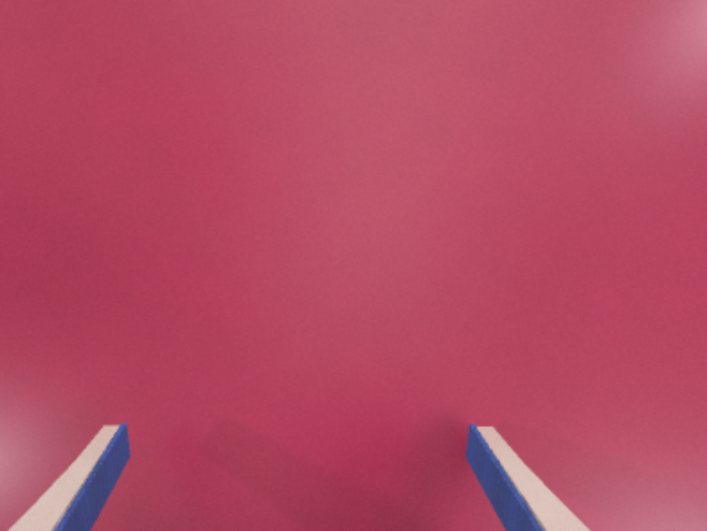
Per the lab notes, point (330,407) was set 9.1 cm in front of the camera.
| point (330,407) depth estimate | 9.1 cm |
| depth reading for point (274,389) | 9.2 cm |
